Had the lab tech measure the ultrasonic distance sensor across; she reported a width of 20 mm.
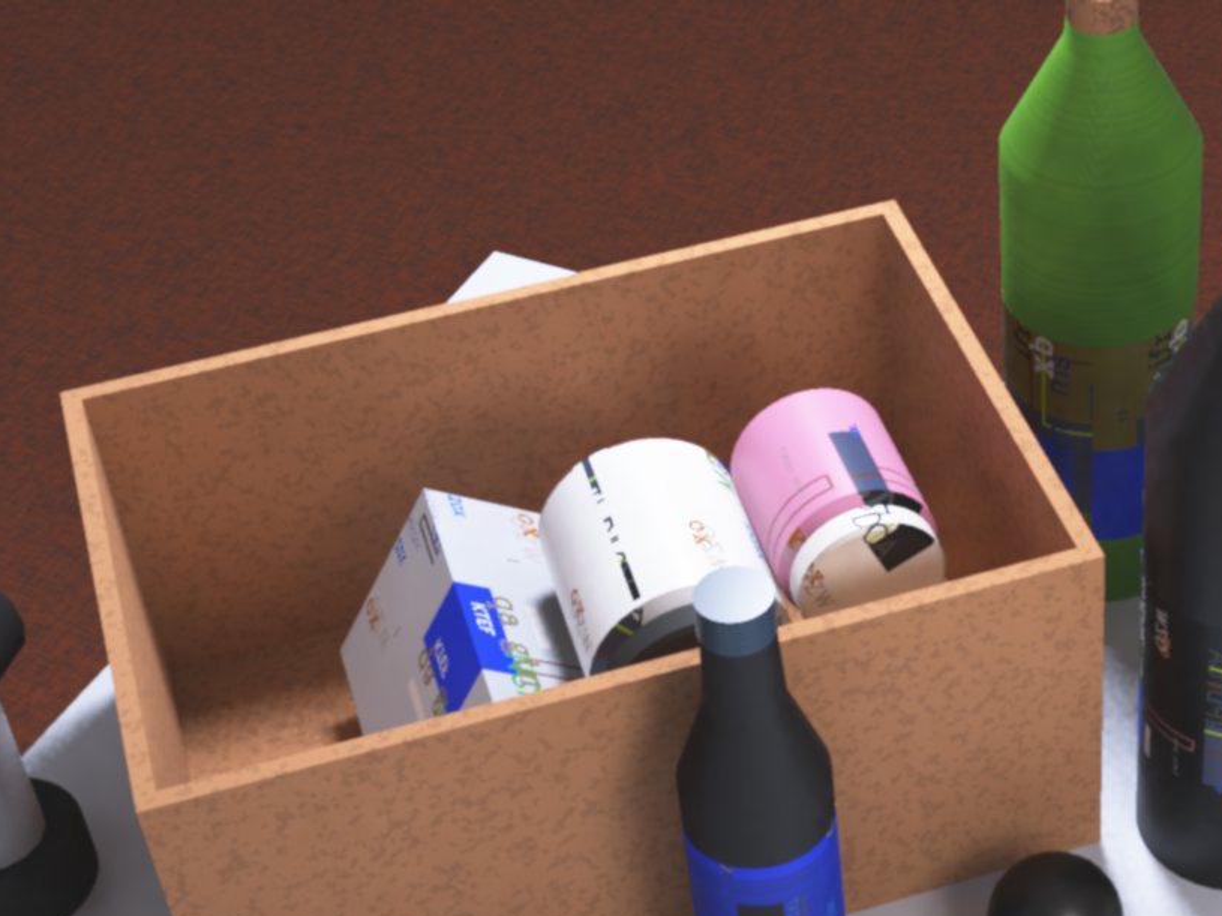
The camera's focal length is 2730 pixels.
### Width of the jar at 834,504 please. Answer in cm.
6.7 centimetres

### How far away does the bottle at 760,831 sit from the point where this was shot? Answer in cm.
102.5 centimetres

